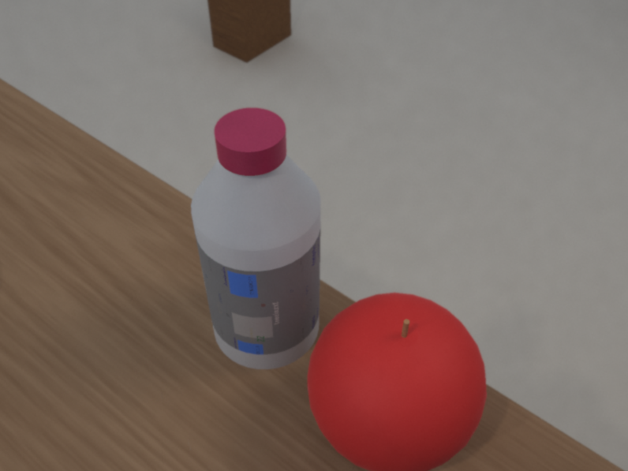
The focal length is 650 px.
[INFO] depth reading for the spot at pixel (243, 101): 187.8 cm.
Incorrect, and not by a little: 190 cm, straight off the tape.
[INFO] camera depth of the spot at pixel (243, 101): 190 cm.
